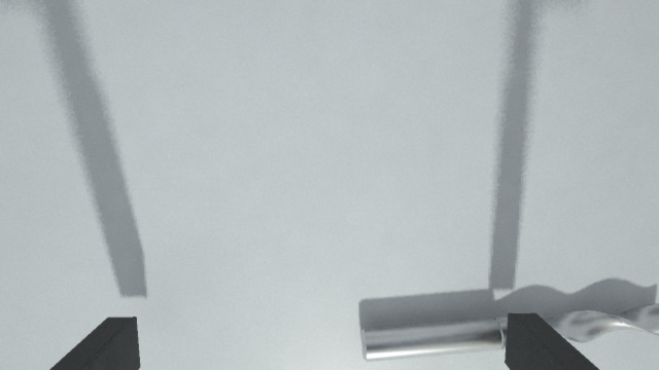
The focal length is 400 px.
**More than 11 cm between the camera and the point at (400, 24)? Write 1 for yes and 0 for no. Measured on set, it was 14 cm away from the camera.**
1

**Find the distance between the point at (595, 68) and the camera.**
14 cm.

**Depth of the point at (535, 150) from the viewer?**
Depth: 15 cm.

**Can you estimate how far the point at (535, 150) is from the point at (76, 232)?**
I get 17 cm.

